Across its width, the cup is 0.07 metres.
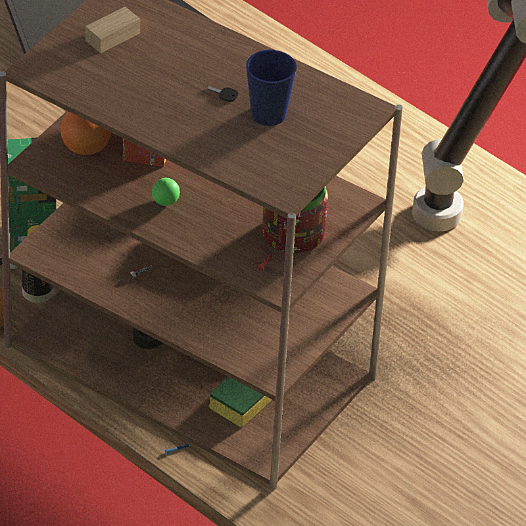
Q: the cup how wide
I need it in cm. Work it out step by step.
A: Actual size = 7.0 cm (your figure)
Answer: 7.0 cm
